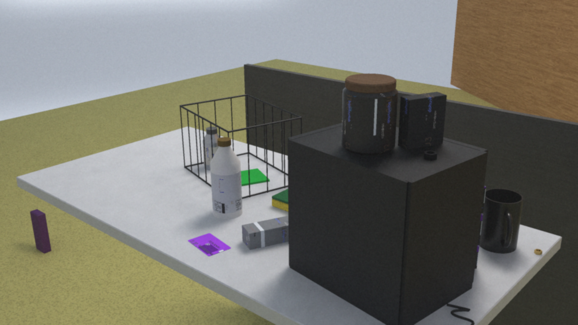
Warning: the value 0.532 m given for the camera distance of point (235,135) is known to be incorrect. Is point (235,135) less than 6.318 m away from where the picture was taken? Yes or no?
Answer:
yes
